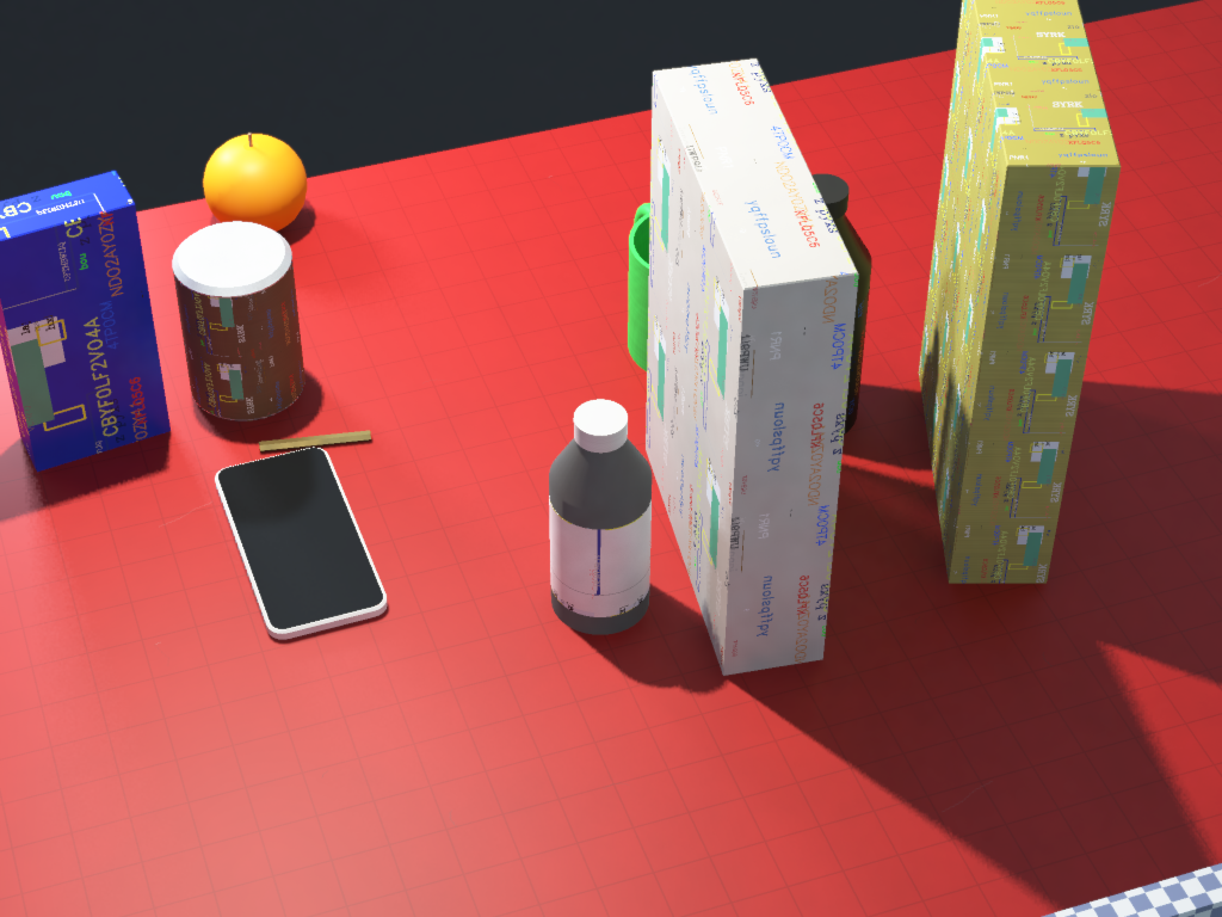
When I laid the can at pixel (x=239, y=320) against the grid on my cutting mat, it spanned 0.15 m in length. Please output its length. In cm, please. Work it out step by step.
True size = 15.0 cm (given)
No estimate is needed, so the answer is 15.0 cm.
